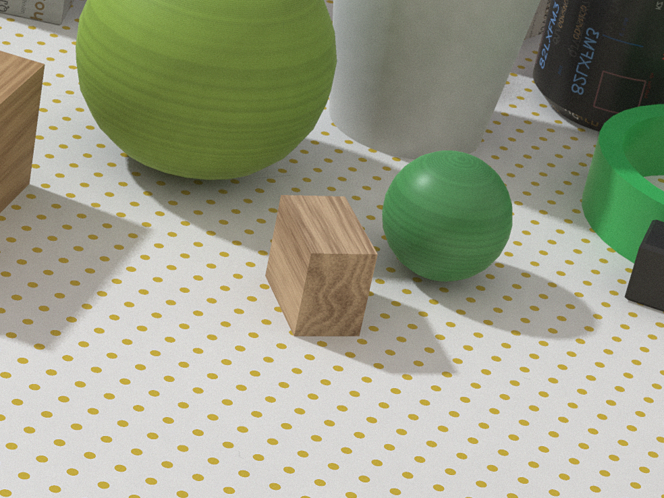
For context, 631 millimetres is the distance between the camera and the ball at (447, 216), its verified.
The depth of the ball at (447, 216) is 631 millimetres.
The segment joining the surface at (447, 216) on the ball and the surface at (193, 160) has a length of 82 millimetres.
